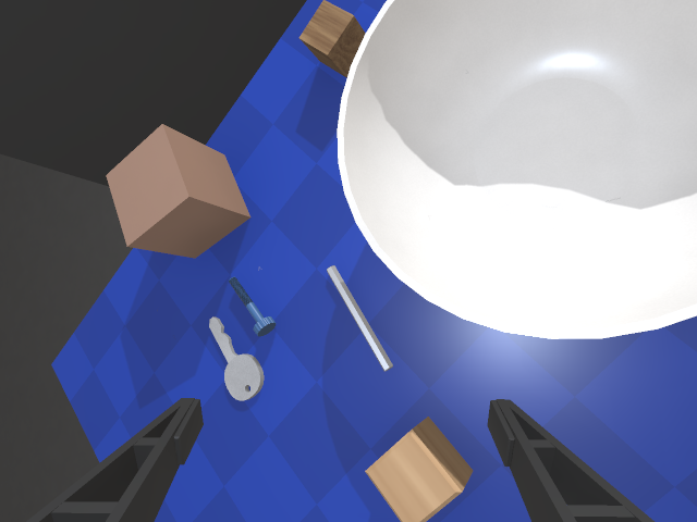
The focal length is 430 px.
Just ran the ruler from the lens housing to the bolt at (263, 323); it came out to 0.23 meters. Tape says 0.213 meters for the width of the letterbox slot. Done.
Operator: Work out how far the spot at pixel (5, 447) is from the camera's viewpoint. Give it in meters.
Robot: 1.609 meters
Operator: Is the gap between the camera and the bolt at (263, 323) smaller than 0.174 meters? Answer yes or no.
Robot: no
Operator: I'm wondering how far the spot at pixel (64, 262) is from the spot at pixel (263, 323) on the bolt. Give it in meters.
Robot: 1.702 meters
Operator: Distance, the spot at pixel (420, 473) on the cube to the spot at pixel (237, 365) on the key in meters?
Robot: 0.121 meters
